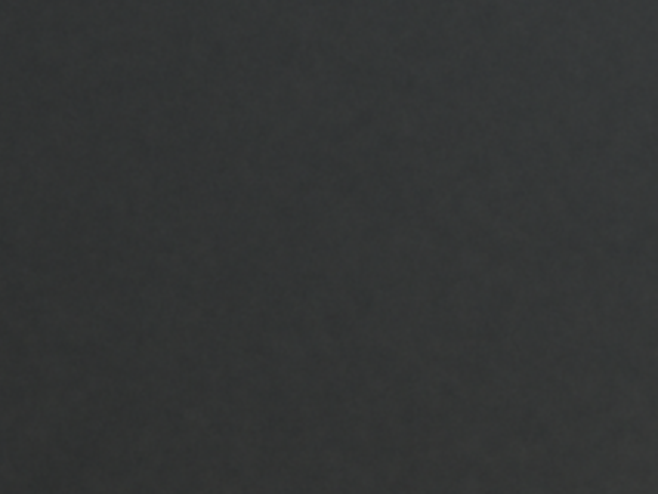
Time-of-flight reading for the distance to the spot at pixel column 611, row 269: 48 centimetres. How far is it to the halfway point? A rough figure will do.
24 centimetres.
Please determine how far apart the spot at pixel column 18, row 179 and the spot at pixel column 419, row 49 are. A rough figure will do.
9 centimetres.
